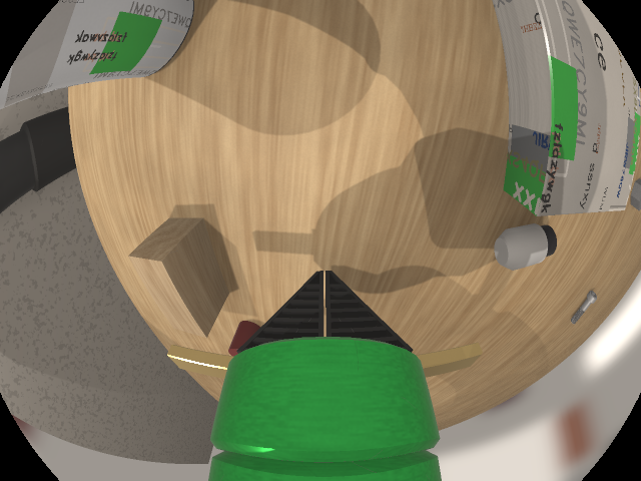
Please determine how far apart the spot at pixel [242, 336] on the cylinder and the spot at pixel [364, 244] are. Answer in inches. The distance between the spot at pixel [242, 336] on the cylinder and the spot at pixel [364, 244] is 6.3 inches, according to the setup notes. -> 6.3 inches
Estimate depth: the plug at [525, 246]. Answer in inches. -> 4.2 inches
